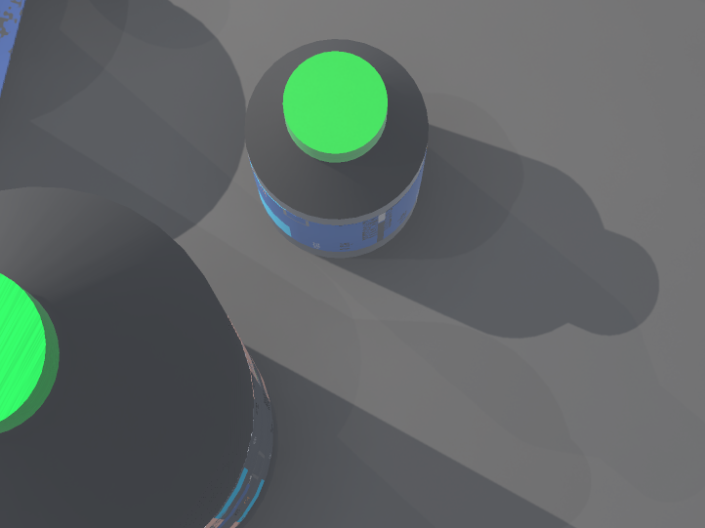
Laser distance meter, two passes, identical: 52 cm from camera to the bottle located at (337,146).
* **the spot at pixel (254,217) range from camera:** 63 cm
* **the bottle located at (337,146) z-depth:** 52 cm
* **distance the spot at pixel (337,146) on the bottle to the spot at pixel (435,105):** 12 cm
